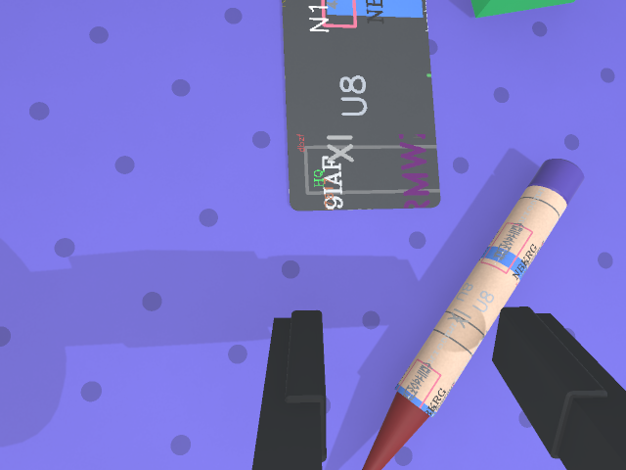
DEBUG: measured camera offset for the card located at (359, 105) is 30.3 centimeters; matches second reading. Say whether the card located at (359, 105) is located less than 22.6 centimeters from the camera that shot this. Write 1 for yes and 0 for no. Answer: 0
